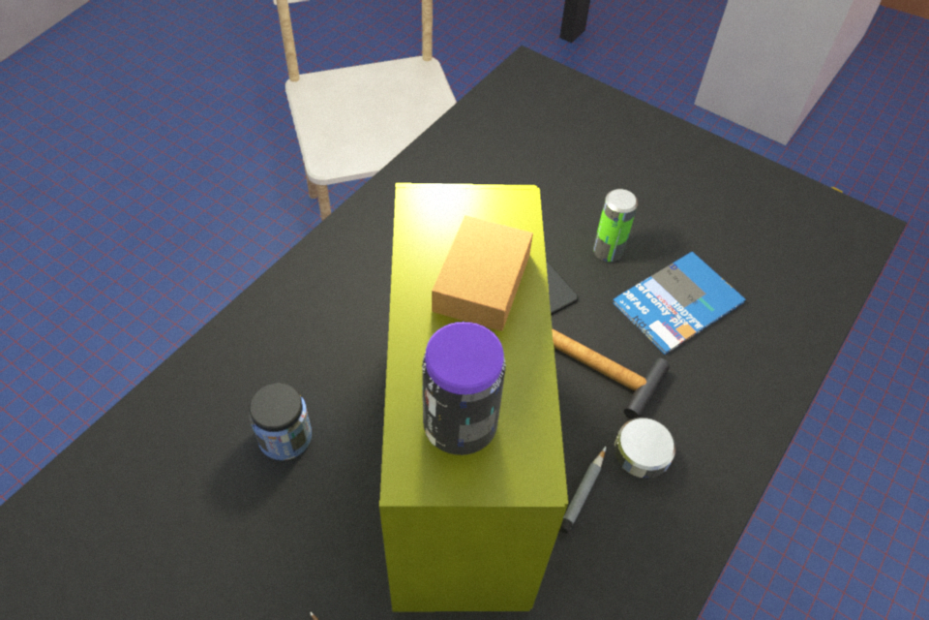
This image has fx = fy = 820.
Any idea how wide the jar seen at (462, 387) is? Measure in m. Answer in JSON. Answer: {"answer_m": 0.073}
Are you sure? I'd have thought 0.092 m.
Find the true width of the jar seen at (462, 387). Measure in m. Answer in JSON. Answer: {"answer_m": 0.073}
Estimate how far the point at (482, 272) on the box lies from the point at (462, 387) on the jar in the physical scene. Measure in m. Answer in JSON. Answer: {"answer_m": 0.225}
